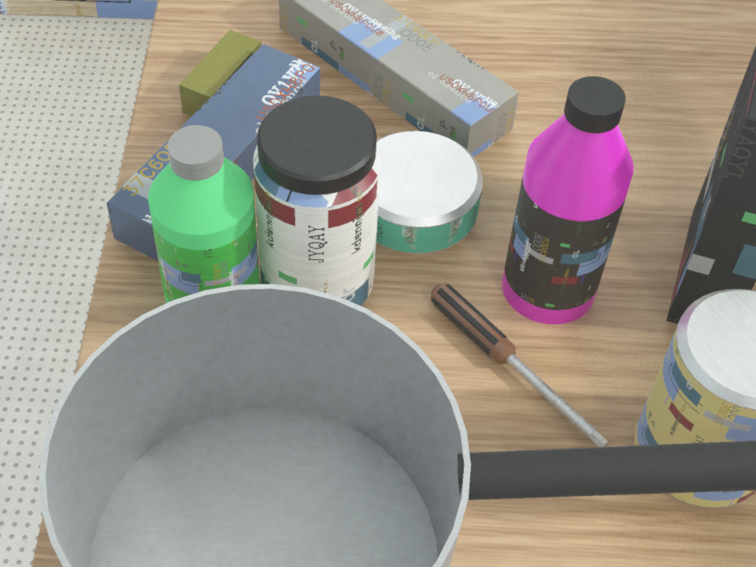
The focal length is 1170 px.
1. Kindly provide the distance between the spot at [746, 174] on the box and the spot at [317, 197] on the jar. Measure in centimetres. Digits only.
22.7
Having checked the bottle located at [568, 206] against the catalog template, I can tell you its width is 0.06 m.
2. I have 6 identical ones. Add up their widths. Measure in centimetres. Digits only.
36
